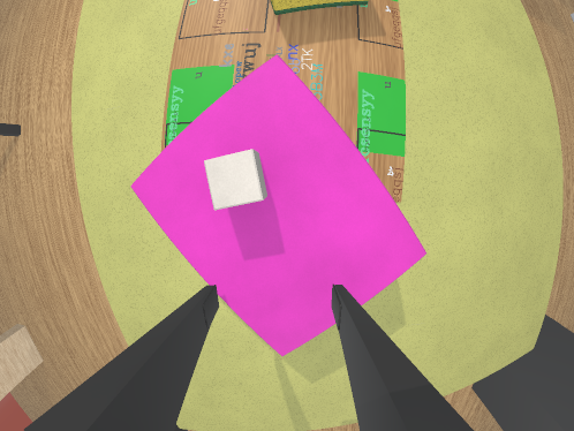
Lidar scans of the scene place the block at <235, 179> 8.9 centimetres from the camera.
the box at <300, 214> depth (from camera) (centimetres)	11
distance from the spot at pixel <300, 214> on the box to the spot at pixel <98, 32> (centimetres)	25.4
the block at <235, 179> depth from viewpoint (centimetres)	8.9
